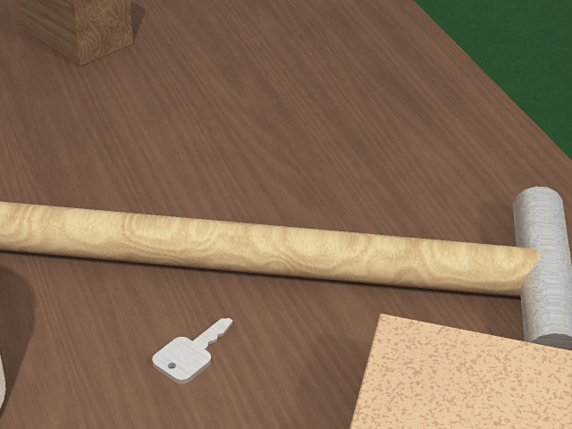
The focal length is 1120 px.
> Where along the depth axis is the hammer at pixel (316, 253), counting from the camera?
561 mm
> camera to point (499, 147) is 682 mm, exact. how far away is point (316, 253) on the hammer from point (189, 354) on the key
84 mm
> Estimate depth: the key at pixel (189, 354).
539 mm
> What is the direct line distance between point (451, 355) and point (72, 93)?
327 mm
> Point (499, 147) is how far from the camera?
682 mm
